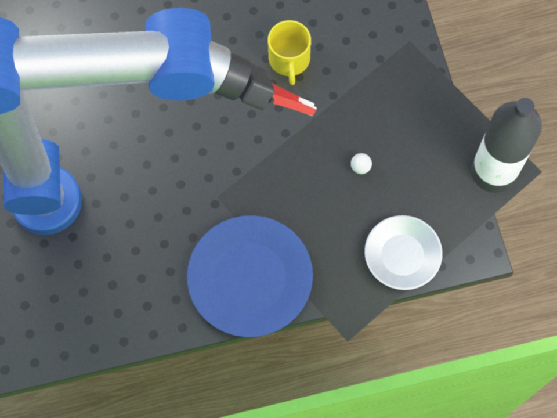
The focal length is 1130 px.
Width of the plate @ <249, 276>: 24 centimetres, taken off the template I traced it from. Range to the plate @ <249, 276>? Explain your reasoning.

Actual size = 24.0 cm (as stated)
Edges: (187, 276), (312, 276)
Apparent size = 312 - 187 = 125 px
Distance = focal length * actual size / apparent size = 1130 * 24.0 / 125 = 217.0 cm
